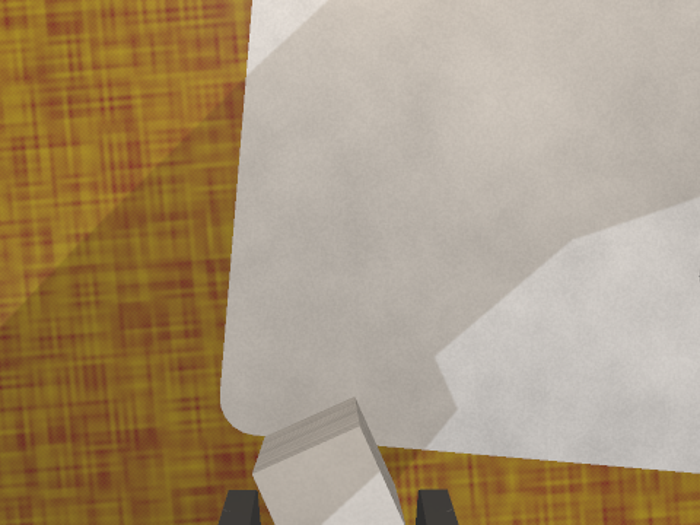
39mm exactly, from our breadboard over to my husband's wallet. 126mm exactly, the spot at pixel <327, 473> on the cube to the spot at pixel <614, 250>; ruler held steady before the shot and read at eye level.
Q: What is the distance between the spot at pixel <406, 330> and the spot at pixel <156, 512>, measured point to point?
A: roughly 111mm
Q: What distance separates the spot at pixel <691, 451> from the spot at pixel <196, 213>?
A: roughly 196mm
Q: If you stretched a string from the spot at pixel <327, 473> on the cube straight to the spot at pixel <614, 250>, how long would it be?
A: 126mm
